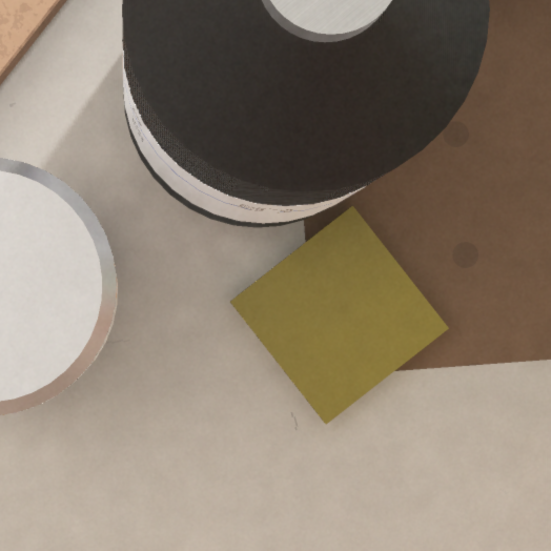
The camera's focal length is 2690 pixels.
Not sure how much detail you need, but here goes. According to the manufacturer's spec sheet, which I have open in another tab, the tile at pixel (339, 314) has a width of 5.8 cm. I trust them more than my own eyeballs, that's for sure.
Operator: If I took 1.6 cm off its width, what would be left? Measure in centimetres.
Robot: 4.2 cm
